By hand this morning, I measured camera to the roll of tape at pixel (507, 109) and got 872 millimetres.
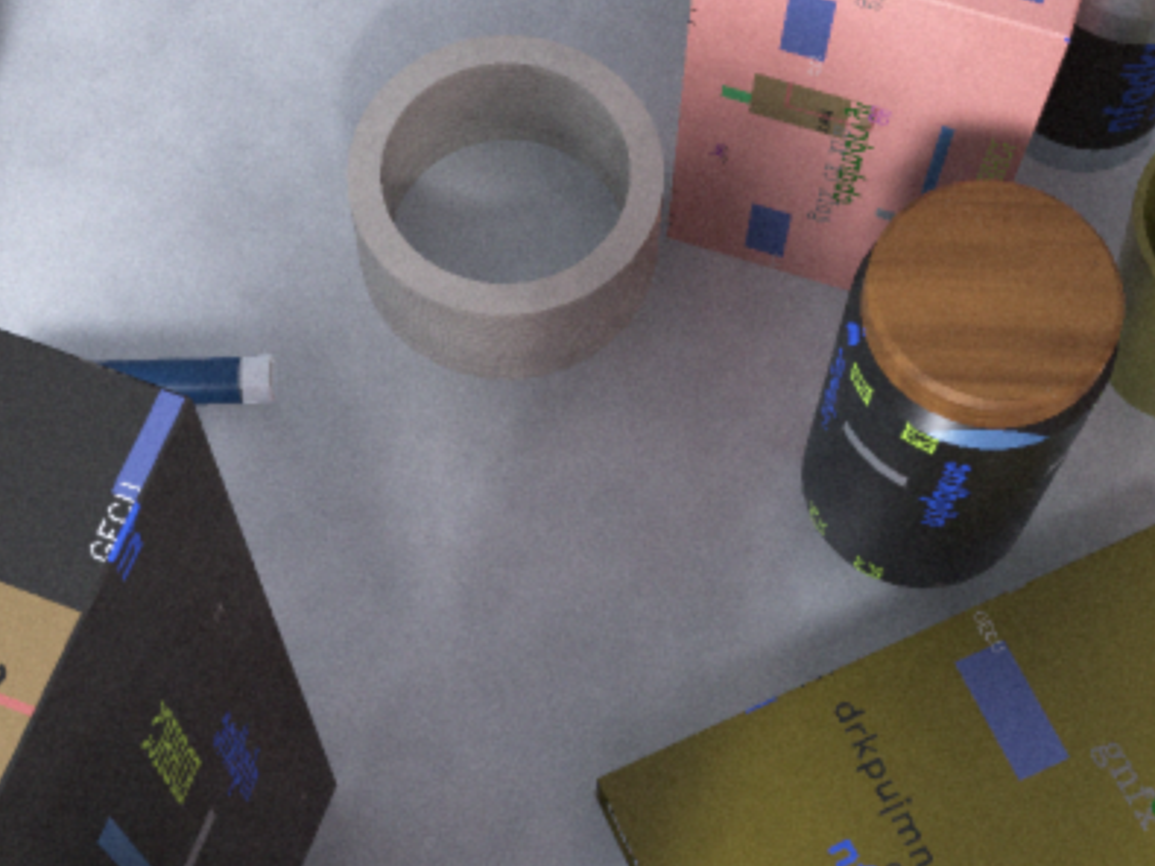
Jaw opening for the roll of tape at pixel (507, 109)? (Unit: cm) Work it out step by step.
Depth = 87.2 cm (given)
Edge pixels: (352, 207), (659, 207)
Span in pixels = 659 − 352 = 307 px
Focal length ≈ 2240 px
Real span = depth × span in pixels / focal length = 87.2 × 307 / 2240 = 12.0 cm
